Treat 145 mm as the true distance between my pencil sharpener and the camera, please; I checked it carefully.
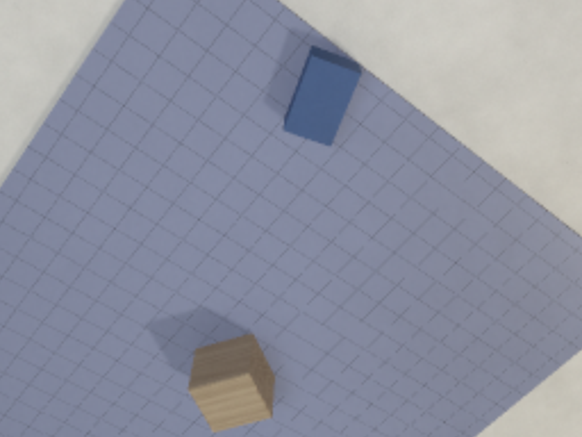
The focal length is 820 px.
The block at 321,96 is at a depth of 406 mm.
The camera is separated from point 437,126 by 428 mm.
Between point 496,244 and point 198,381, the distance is 191 mm.
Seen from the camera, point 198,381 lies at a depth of 482 mm.
